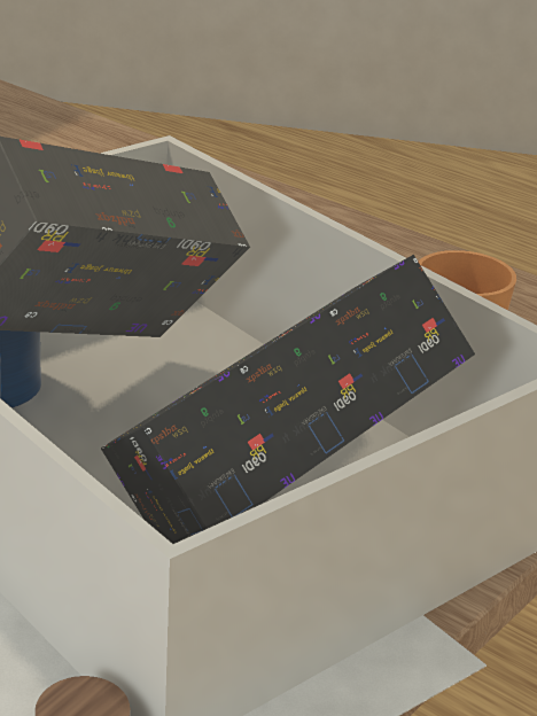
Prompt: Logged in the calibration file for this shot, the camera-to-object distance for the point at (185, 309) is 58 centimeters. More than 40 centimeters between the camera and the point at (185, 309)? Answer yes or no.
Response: yes

